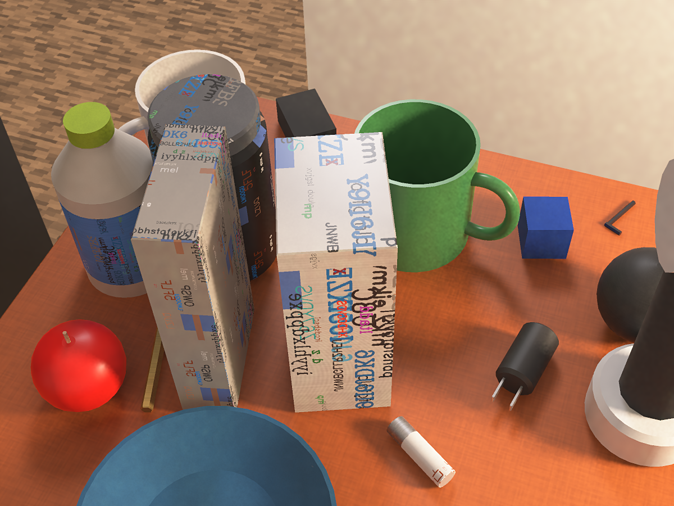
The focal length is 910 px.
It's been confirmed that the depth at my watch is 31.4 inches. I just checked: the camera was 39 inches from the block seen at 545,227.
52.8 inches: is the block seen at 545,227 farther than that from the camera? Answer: no
